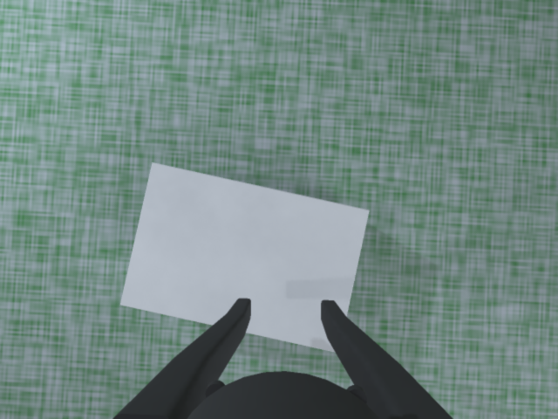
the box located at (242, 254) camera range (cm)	18
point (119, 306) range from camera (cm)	24
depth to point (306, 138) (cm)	24.2
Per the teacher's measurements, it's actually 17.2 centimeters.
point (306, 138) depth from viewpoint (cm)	17.2
